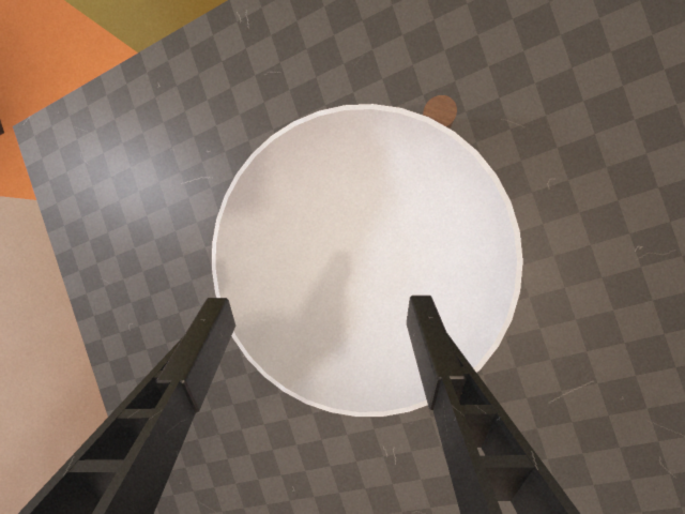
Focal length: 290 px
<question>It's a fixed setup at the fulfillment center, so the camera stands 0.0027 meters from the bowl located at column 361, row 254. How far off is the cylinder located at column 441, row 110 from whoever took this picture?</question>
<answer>0.188 meters</answer>
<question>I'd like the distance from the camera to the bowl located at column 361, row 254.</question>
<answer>0.0027 meters can't be right. It looks like about 0.238 meters.</answer>
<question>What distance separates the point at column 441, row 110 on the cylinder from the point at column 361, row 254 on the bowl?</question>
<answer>0.116 meters</answer>
